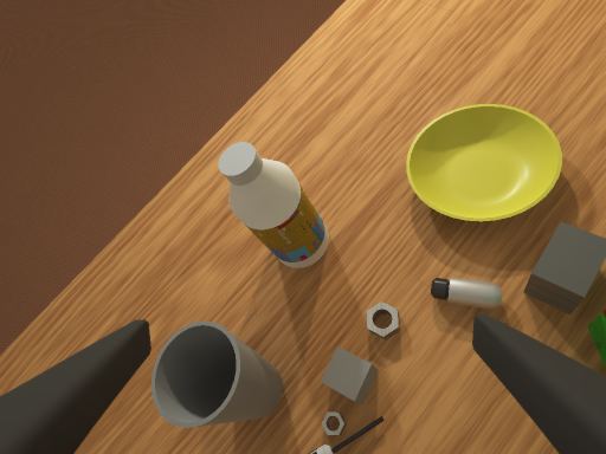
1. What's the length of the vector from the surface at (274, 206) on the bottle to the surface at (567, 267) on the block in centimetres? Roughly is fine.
About 21 centimetres.
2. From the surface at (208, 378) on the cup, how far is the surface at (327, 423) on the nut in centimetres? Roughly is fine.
About 10 centimetres.
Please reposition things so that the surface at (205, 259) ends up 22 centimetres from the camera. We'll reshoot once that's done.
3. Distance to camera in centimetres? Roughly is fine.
About 44 centimetres.
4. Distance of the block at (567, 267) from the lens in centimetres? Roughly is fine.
About 28 centimetres.
